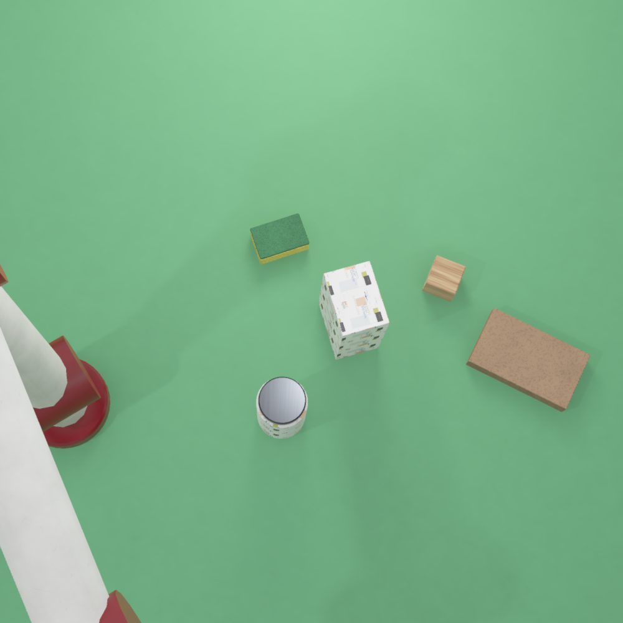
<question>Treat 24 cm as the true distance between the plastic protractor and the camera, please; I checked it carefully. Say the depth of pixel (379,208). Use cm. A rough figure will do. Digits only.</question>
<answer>184</answer>
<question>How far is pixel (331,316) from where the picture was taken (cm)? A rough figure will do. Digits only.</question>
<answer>168</answer>
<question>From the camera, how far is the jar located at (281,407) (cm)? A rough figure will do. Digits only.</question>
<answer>160</answer>
